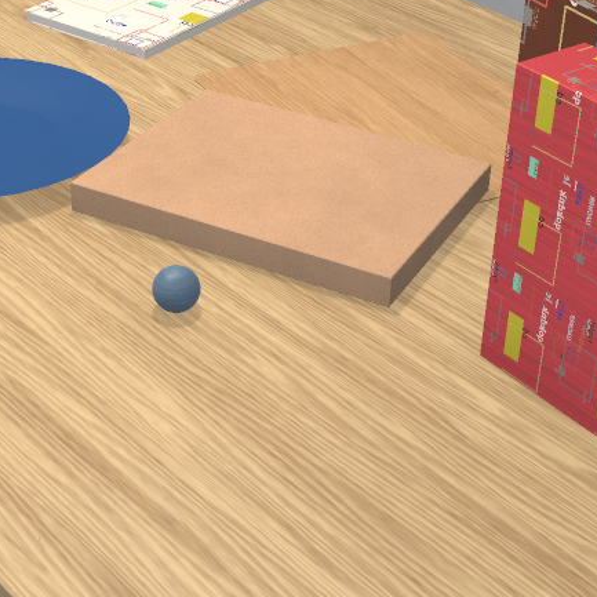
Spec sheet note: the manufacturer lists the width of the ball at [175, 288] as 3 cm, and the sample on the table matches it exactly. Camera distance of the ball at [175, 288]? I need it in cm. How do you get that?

Actual size ≈ 3.0 cm (as stated)
Edge pixels: (152, 288), (199, 288)
Apparent size = 199 − 152 = 47 px
Focal length ≈ 1320 px
Depth = focal length × actual size / apparent size = 1320 × 3.0 / 47 = 84.3 cm
